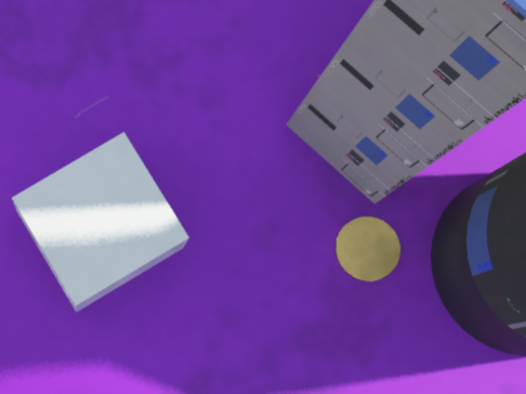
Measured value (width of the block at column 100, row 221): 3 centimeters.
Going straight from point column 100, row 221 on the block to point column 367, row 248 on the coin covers 6.6 centimeters.
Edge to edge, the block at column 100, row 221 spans 3 centimeters.
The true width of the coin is 1.5 centimeters.
